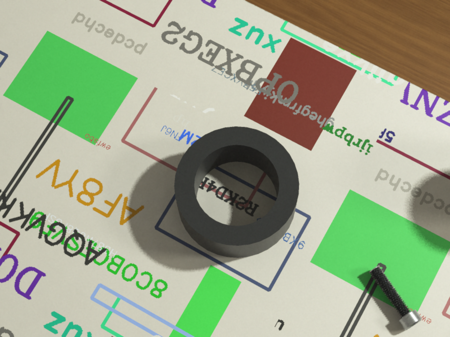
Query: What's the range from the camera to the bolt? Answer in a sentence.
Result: In camera coordinates, the bolt has a depth of 84.8 cm.
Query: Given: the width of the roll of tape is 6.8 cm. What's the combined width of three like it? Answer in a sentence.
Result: That would be 20.4 cm.
